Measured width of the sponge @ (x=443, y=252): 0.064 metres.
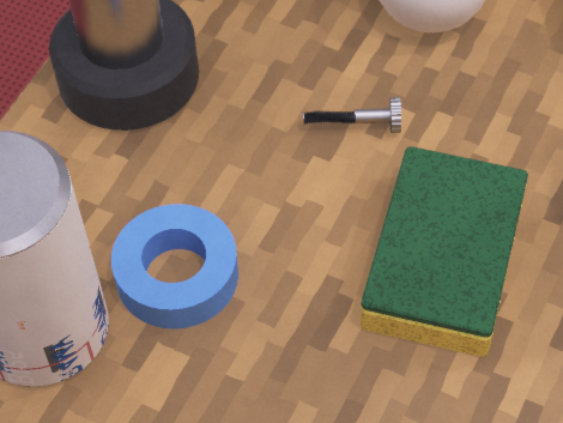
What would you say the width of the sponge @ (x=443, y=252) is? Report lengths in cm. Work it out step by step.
Physical size ≈ 6.4 cm, as given
There's nothing to calculate: the width is 6.4 cm.
